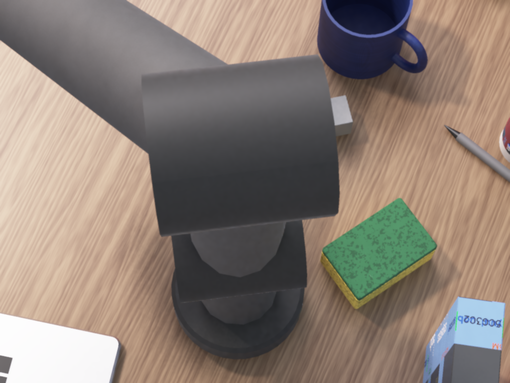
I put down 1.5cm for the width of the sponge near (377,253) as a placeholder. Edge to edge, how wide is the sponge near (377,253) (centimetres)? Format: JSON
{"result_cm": 6.7}
